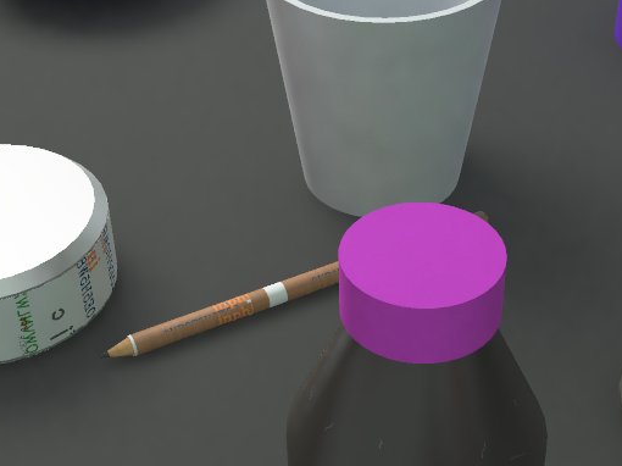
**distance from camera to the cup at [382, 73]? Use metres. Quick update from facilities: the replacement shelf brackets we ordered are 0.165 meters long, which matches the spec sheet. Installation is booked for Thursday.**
0.431 m

